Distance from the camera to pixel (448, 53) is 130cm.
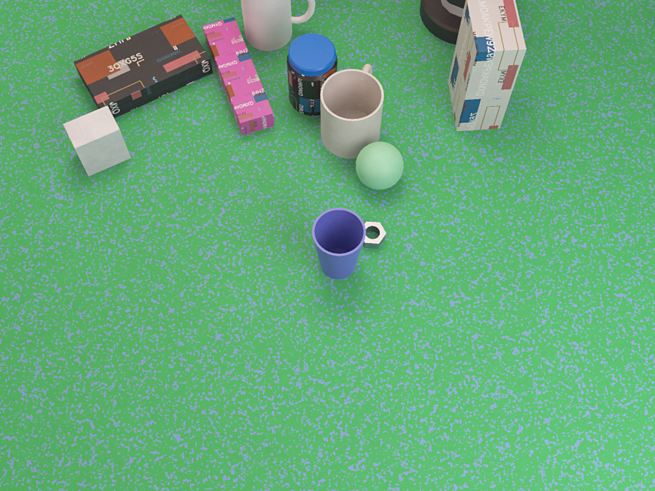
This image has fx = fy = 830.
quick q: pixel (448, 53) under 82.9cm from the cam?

No.

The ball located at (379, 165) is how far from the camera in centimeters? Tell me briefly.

The camera is 113.8cm from the ball located at (379, 165).

